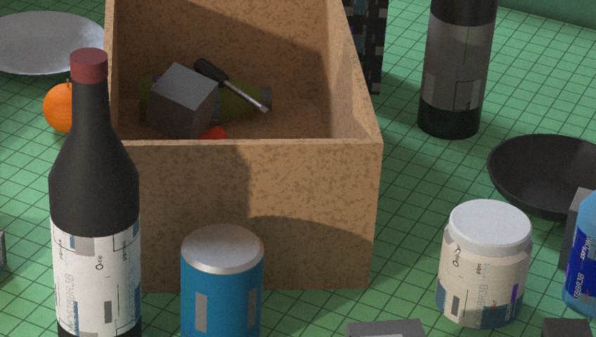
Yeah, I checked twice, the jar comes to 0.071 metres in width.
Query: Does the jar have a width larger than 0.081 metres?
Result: No
